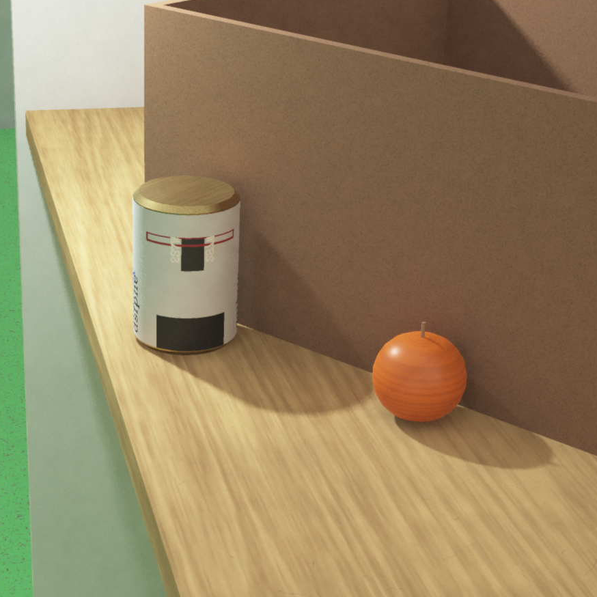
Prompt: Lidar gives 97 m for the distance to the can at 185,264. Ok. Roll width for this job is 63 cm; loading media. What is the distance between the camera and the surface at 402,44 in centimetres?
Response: Approx. 128.4 cm

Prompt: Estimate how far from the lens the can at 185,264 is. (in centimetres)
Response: About 97.3 cm, going by the photo. Is 97 m a typo?

